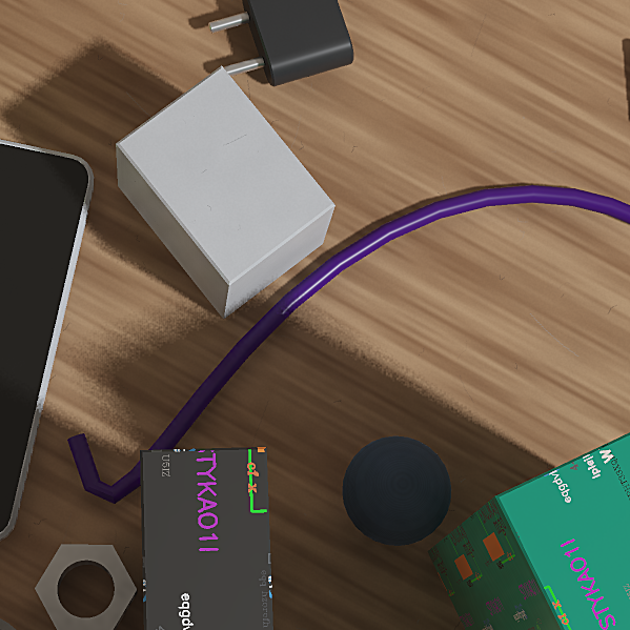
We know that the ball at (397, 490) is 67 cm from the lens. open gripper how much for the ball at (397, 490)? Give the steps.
Depth ≈ 67.0 cm (as stated)
Opposite edges: (358, 529), (435, 452)
Size in the image = √((435 - 358)² + (529 - 452)²) = 109 px
Focal length ≈ 2230 px
True size = depth × size in the image / focal length = 67.0 × 109 / 2230 = 3.3 cm
